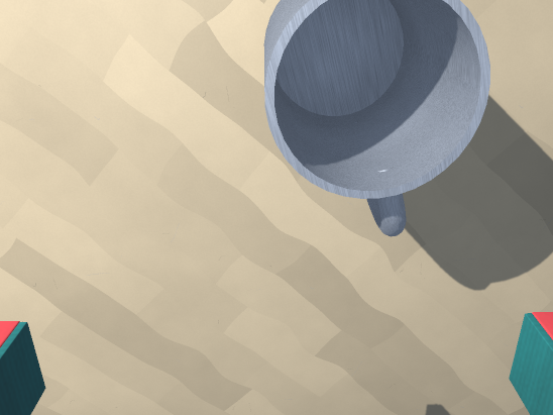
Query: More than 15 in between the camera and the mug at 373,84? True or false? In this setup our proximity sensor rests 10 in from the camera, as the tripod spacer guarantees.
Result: False.
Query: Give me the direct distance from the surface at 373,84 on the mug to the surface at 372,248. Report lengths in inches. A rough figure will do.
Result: roughly 4 in
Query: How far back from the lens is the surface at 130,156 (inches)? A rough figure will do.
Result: It's about 10 in away.
